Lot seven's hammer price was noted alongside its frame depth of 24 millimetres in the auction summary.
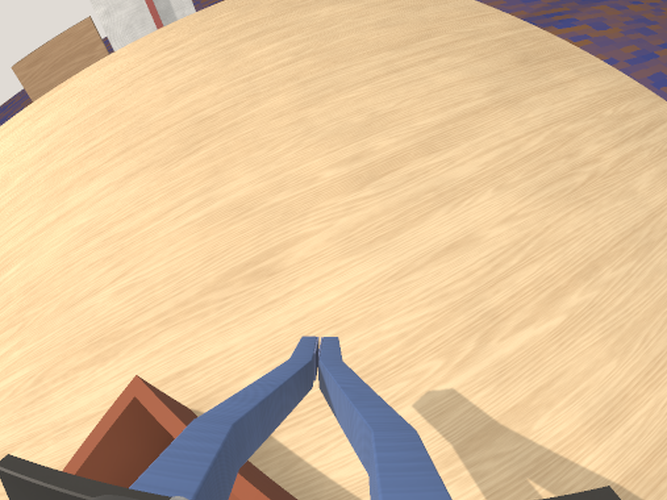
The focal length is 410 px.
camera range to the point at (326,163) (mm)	325
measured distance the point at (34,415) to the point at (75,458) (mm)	128
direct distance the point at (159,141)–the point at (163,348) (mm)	256
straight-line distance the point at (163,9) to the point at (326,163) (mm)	1856
